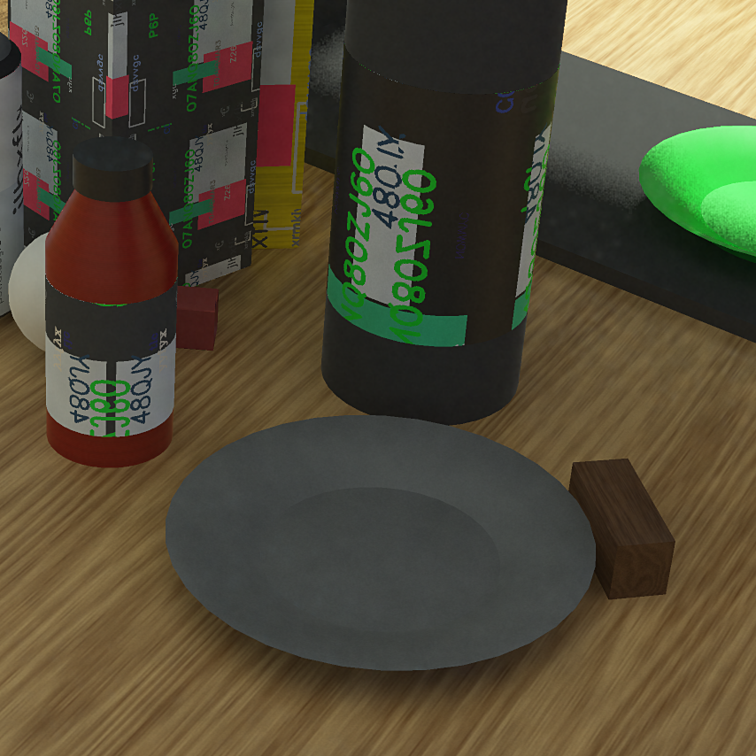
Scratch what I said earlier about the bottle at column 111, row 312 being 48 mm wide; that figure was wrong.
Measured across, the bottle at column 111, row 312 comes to 50 mm.
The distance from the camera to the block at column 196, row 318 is 925 mm.
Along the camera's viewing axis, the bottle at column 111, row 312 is 812 mm out.
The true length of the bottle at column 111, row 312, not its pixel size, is 134 mm.
